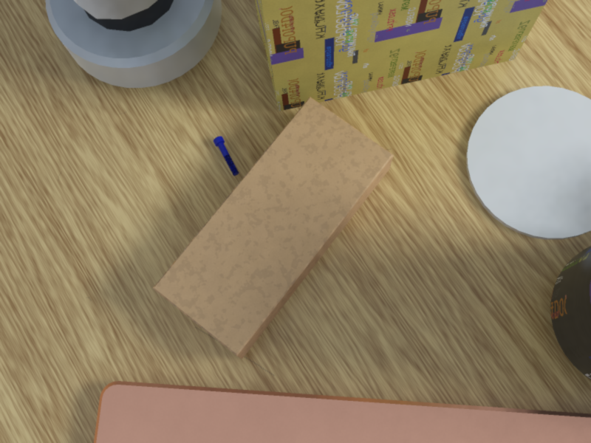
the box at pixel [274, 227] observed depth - 38.3 cm.
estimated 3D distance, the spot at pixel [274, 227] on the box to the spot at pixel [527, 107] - 17.1 cm.
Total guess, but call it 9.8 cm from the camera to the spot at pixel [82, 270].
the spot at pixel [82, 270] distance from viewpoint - 40.9 cm.
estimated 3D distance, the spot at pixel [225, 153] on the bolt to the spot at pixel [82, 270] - 10.9 cm.
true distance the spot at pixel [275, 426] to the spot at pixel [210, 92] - 20.5 cm.
